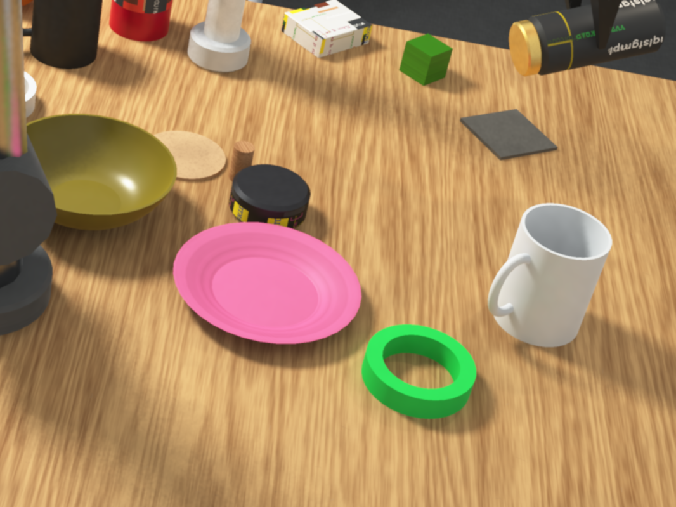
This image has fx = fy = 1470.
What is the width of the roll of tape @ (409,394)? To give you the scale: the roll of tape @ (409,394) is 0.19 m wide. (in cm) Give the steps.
Real span = 19.0 cm (from the question)
So the width is 19.0 cm.
